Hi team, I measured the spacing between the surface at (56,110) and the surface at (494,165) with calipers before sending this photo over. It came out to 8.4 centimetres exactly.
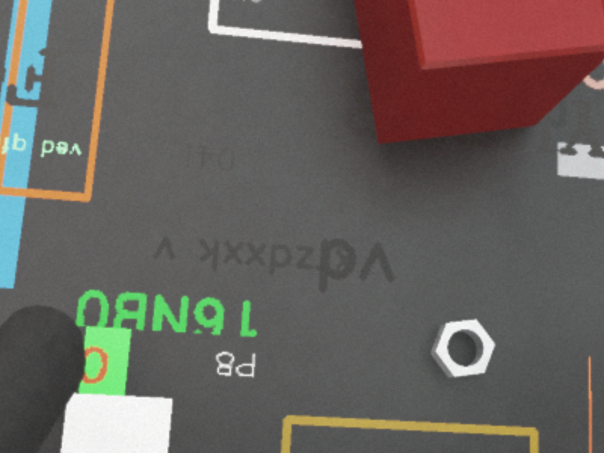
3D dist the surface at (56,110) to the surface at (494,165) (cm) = 8.4
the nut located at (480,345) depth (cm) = 17.9
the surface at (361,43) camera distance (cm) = 19.1
